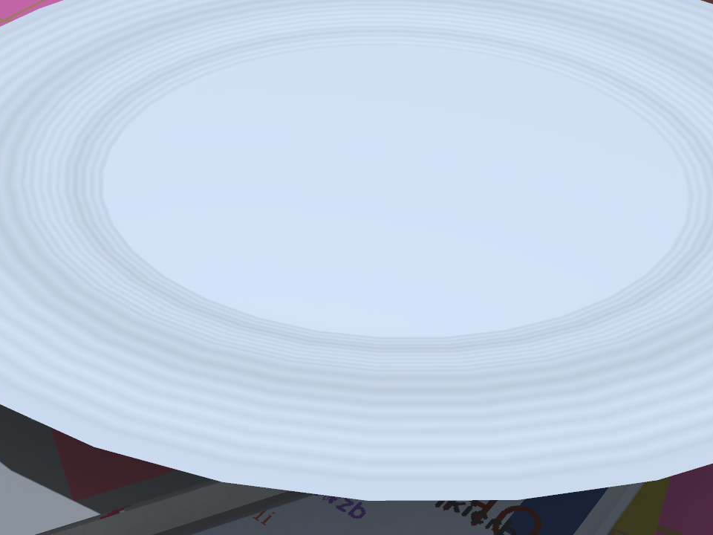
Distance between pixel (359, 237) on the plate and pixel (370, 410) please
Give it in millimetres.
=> About 58 mm.
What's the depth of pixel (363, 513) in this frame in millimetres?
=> About 162 mm.
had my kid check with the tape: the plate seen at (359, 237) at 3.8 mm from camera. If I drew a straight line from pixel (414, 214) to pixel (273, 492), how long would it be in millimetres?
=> About 69 mm.
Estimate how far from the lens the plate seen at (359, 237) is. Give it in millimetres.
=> Roughly 201 mm. The 3.8 mm figure must have the wrong number or unit.
